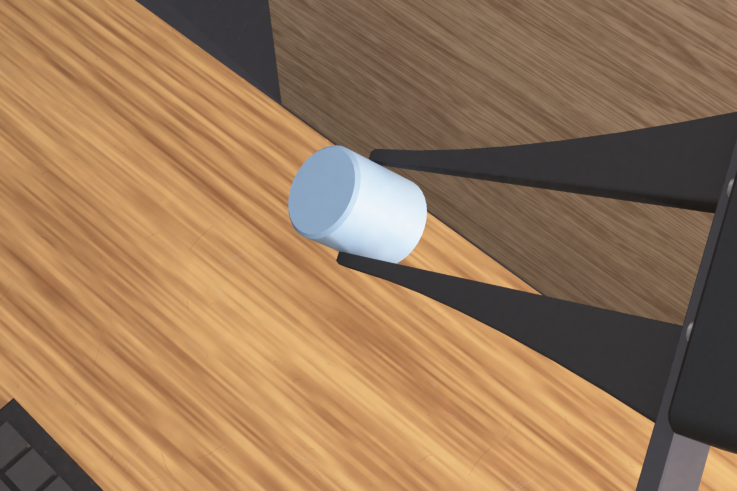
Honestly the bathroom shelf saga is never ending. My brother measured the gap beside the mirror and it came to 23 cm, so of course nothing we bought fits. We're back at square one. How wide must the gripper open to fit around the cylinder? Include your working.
Depth ≈ 34.1 cm
Opposite edges: (336, 249), (378, 165)
Apparent span = √((378 - 336)² + (249 - 165)²) = 94 px
Focal length ≈ 1120 px
Real span = depth · apparent span / focal length = 34.1 · 94 / 1120 = 2.9 cm
